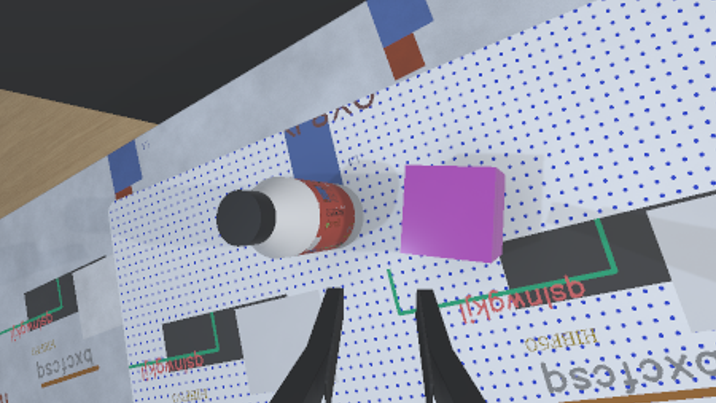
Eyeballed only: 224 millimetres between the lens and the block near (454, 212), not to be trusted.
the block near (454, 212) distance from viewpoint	228 millimetres
